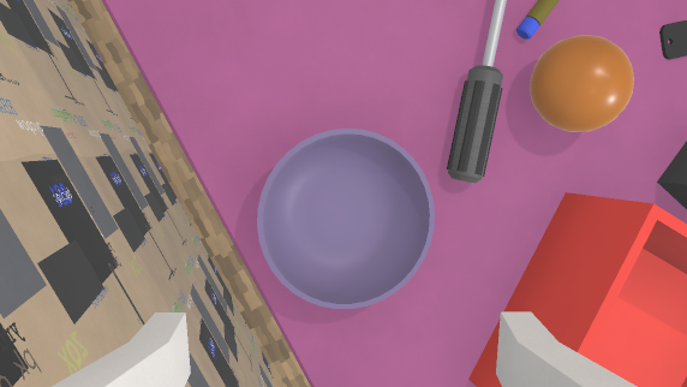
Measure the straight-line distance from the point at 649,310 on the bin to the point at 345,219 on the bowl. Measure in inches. 8.8 inches
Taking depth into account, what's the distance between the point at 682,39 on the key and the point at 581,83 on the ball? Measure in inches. 4.9 inches
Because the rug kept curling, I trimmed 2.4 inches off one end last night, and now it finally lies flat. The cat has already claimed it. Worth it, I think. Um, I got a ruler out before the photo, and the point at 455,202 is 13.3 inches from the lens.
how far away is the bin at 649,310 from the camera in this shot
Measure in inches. 14.5 inches
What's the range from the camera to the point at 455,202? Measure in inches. 13.3 inches
